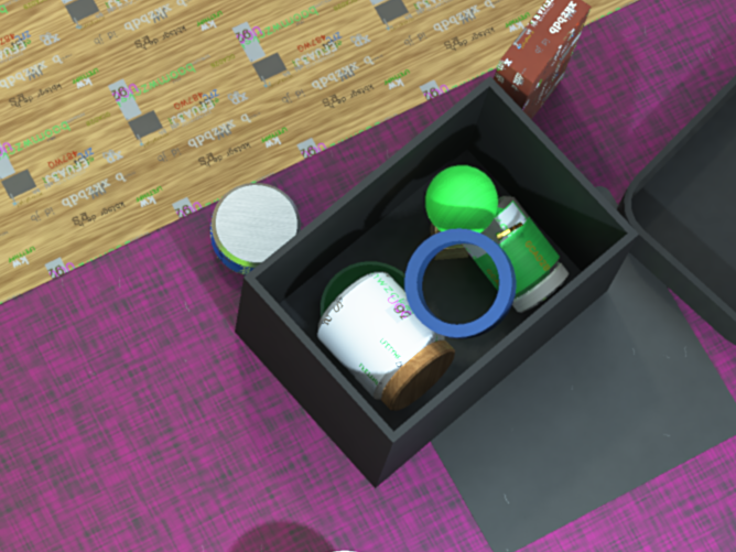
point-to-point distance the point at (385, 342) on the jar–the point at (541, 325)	14 cm
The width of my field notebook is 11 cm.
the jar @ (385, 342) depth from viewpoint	268 cm
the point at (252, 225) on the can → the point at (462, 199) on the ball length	22 cm
